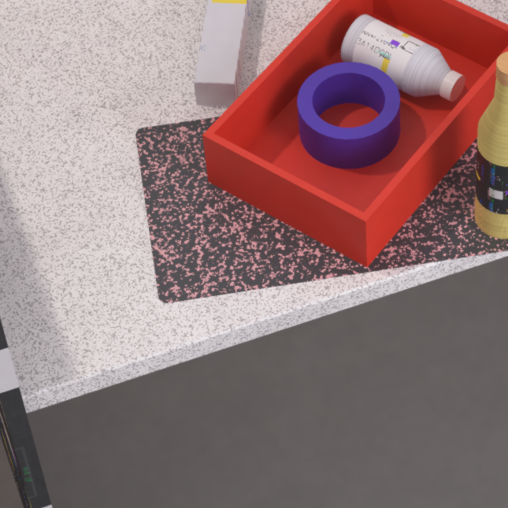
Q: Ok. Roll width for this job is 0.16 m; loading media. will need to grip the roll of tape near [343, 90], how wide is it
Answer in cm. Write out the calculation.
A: Depth ≈ 210.6 cm
Edges: (298, 115), (399, 115)
Span in the image = 399 - 298 = 101 px
Focal length ≈ 2040 px
Real span = depth · span in the image / focal length = 210.6 · 101 / 2040 = 10.4 cm
